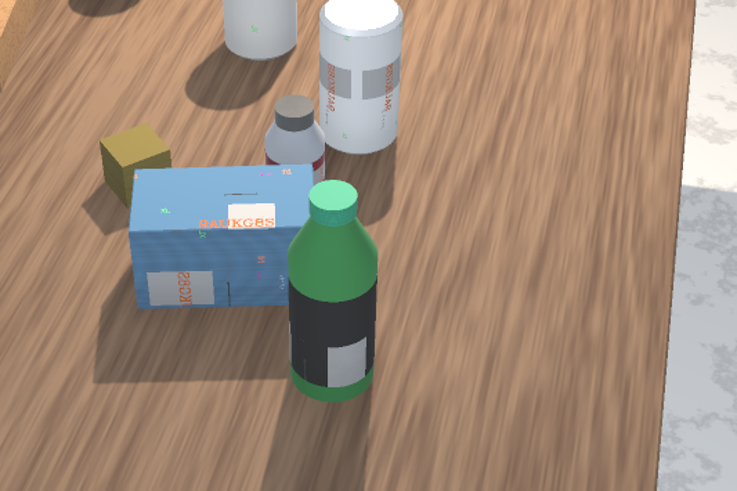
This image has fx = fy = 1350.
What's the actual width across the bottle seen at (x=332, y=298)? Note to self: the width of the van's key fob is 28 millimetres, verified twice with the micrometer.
56 millimetres
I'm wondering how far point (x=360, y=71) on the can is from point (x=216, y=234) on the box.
209 millimetres
